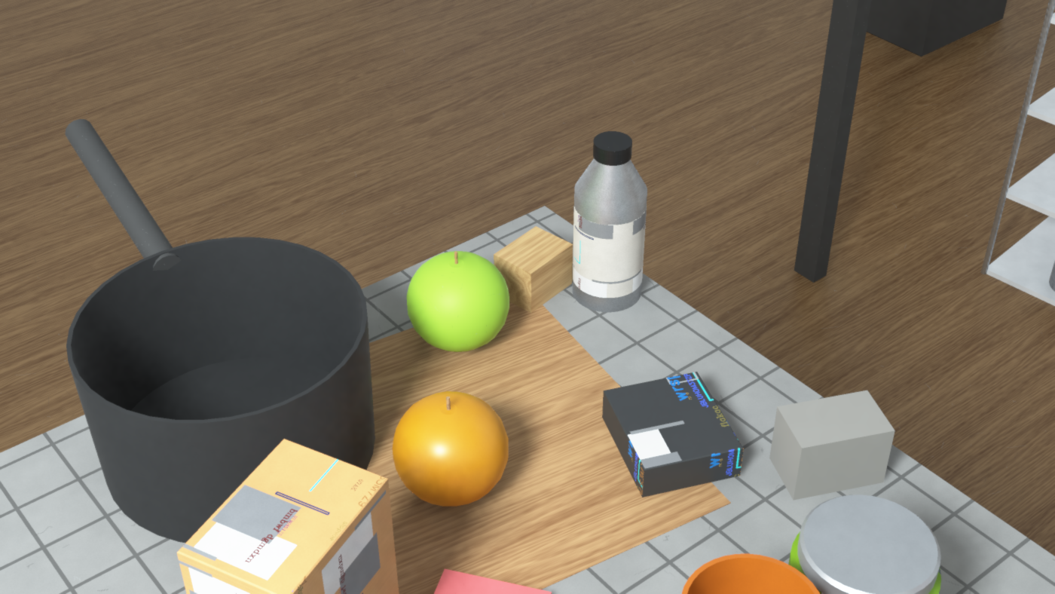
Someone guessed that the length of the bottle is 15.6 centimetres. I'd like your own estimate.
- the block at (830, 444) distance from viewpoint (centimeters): 91.7
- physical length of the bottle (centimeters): 15.2
